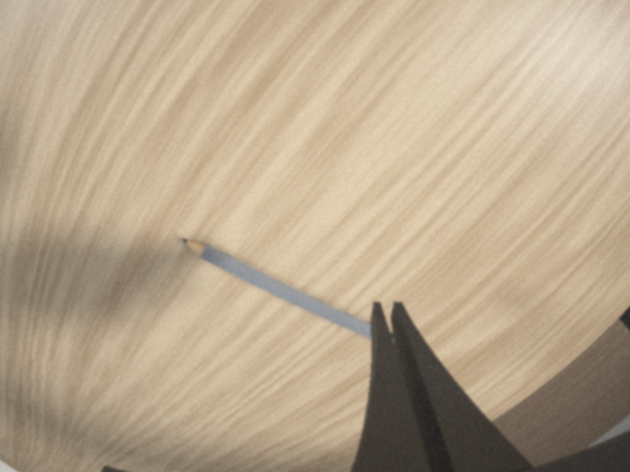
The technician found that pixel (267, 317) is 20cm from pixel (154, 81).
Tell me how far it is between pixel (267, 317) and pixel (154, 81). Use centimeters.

20 centimeters

